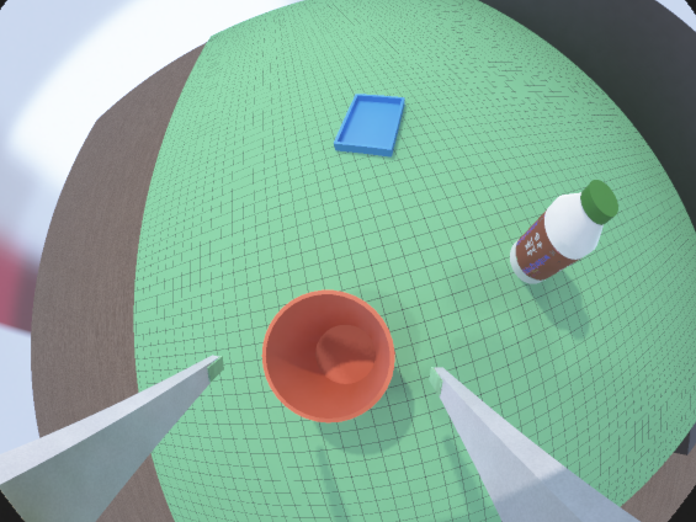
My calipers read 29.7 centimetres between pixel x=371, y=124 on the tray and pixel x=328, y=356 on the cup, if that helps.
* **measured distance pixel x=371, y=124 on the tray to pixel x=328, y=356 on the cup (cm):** 29.7
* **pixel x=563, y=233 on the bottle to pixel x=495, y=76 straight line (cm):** 38.4
